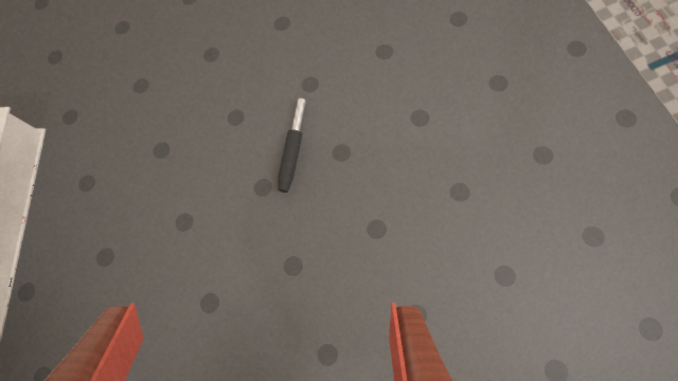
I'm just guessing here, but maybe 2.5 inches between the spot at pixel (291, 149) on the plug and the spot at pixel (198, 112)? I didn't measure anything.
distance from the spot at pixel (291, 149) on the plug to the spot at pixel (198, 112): 2.3 inches
